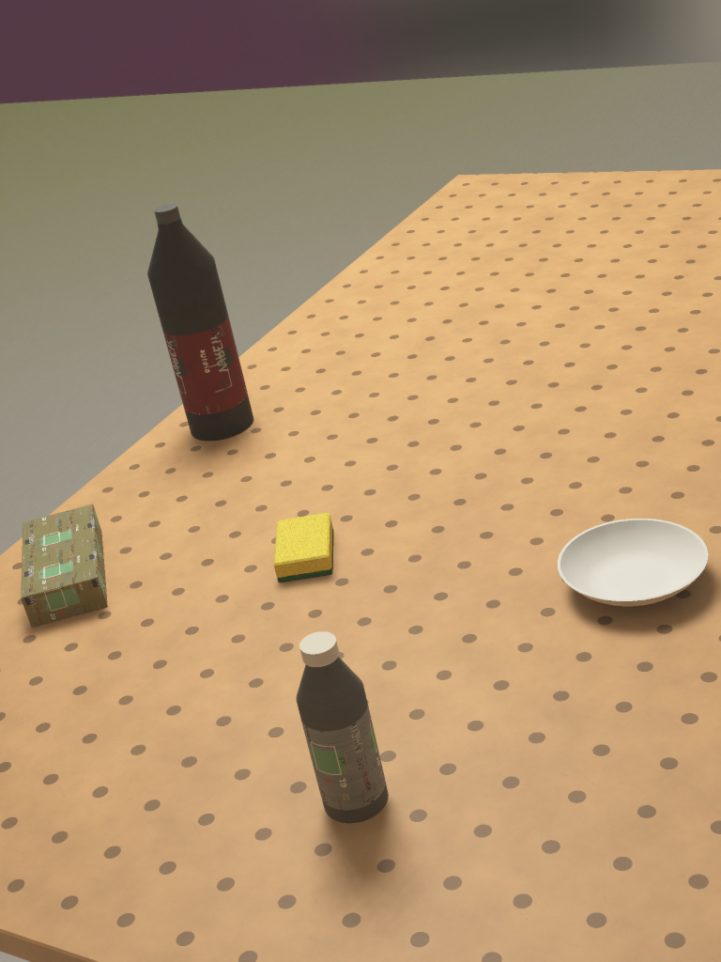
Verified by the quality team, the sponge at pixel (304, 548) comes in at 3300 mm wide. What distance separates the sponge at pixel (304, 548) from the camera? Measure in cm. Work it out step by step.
3300 mm can't be right, so I'll go by the picture.
Real span ≈ 6.4 cm
Endpoints: (275, 552), (333, 543)
Apparent span = √((333 − 275)² + (552 − 543)²) = 59 px
Focal length ≈ 1380 px
Depth = focal length × real span / apparent span = 1380 × 6.4 / 59 = 149.7 cm
